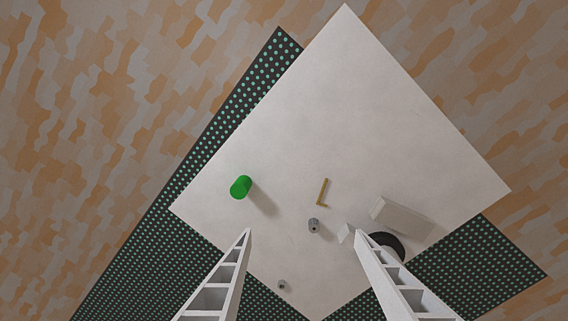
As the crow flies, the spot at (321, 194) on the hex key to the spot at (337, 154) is 8.5 centimeters.
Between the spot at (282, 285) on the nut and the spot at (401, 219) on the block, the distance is 30.2 centimeters.
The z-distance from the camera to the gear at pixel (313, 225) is 40.6 centimeters.
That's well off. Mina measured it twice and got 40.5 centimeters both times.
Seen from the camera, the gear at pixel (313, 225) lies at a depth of 40.5 centimeters.
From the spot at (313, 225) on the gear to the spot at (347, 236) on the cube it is 6.6 centimeters.
